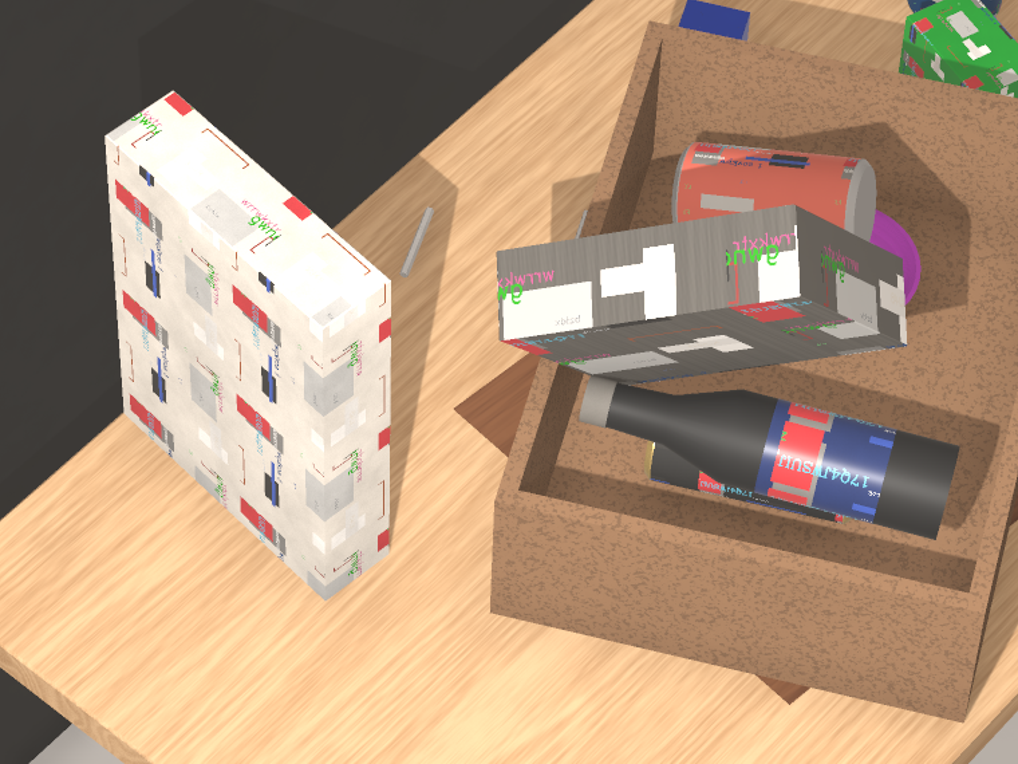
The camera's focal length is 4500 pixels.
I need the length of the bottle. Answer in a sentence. The span of the bottle along its longest direction is 0.23 m.
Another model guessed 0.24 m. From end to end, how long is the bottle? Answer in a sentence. The span of the bottle along its longest direction is 0.23 m.
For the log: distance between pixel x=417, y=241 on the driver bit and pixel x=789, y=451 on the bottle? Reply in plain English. Straight-line distance, pixel x=417, y=241 on the driver bit to pixel x=789, y=451 on the bottle: 0.35 m.
